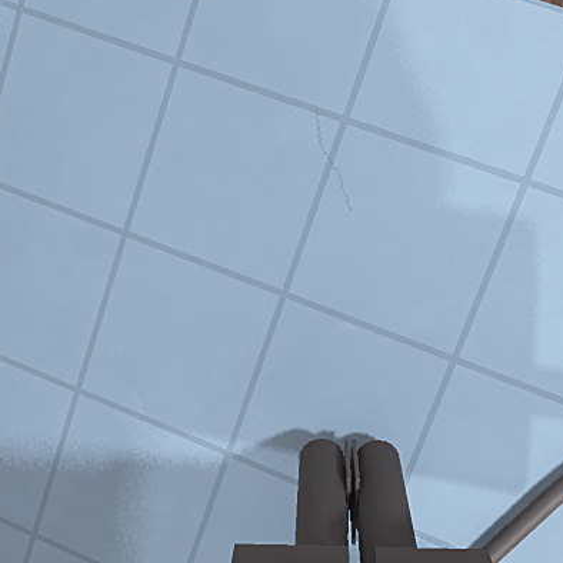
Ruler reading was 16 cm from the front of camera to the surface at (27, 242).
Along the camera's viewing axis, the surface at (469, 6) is 13.3 cm out.
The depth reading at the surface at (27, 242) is 16 cm.
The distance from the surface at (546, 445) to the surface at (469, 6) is 9.4 cm.
